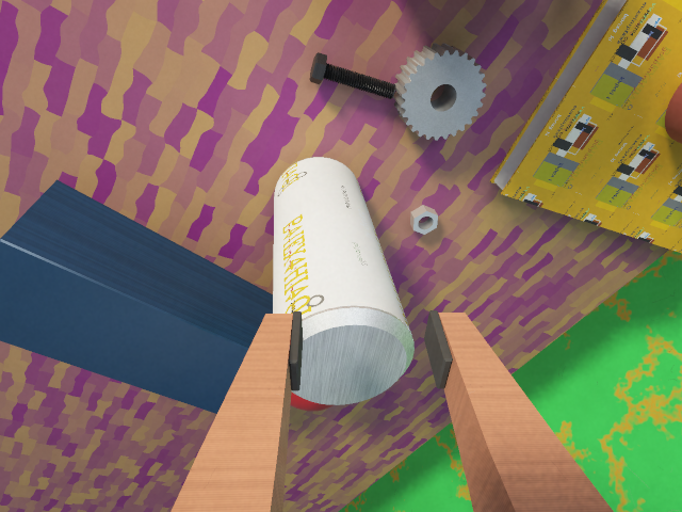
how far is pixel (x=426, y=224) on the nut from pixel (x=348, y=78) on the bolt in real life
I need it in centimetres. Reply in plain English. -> Around 11 cm.
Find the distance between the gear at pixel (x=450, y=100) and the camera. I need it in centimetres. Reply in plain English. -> Approximately 21.7 cm.
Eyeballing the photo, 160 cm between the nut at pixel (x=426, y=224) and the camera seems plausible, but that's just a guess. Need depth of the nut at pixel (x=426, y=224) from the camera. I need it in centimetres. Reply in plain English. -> Roughly 27.5 cm.
